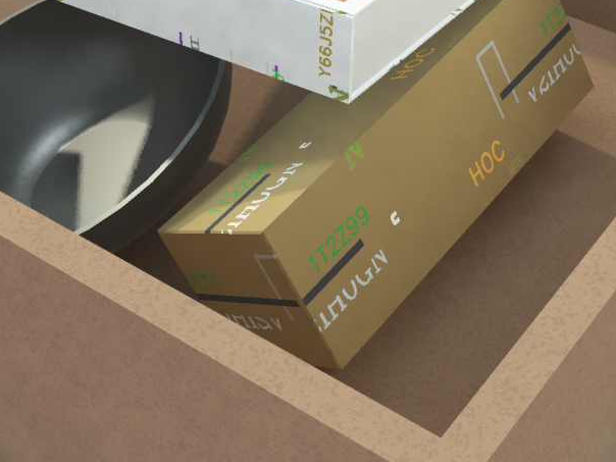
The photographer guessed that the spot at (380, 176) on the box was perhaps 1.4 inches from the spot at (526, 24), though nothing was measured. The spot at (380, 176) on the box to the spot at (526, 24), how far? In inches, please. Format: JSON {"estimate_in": 4.6}
